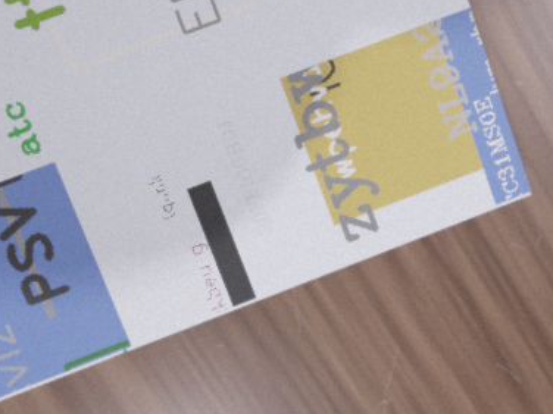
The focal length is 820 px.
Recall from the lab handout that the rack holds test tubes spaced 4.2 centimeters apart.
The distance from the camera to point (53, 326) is 21.7 centimeters.
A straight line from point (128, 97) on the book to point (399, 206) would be 7.7 centimeters long.
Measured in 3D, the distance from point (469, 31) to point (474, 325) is 8.4 centimeters.
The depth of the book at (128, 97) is 21.2 centimeters.
